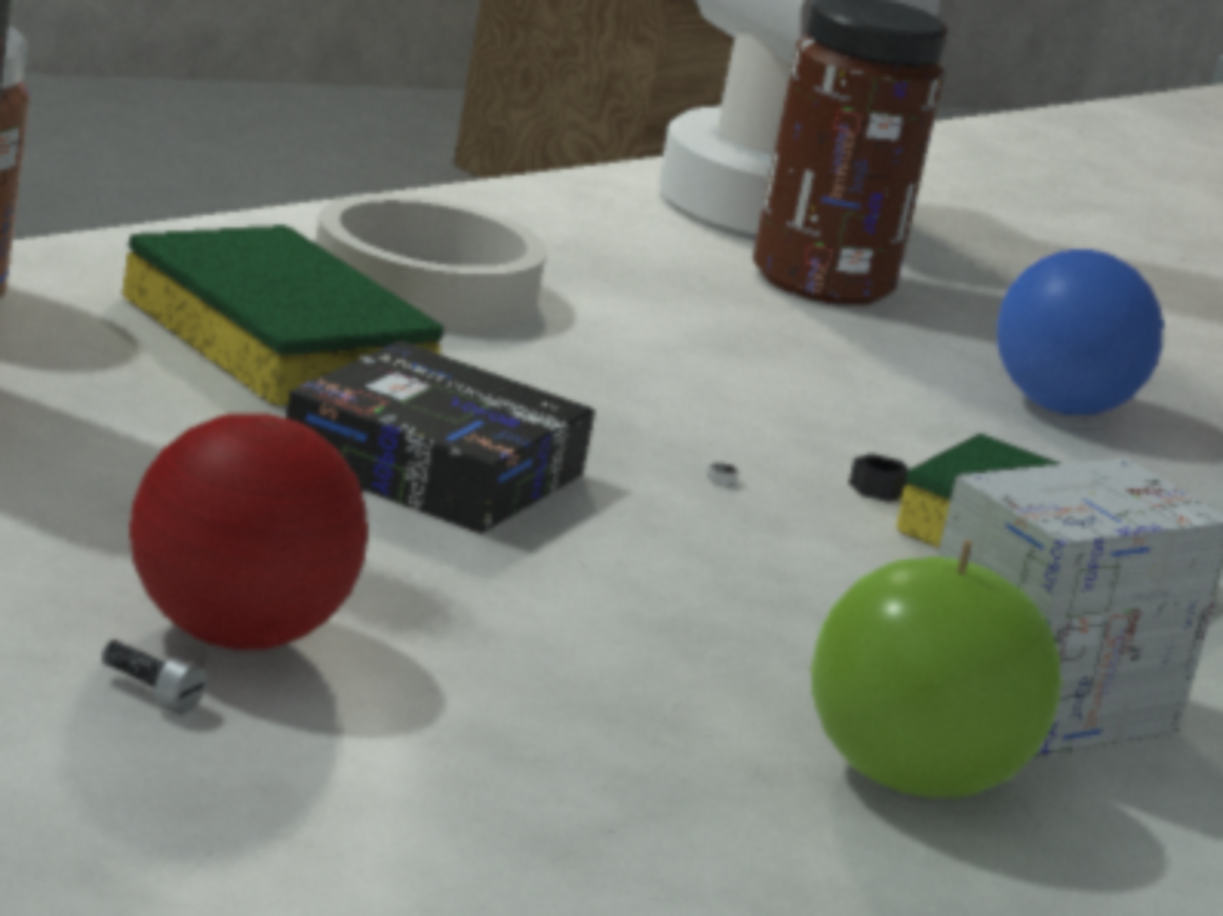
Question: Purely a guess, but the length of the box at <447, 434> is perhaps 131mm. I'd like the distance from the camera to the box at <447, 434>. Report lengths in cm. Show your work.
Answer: True span ≈ 9.8 cm
Edges: (298, 387), (568, 482)
Apparent span = sqrt((568 - 298)^2 + (482 - 387)^2) = 286 px
Focal length ≈ 3160 px
Distance from the camera = focal length * true span / apparent span = 3160 * 9.8 / 286 = 108.3 cm
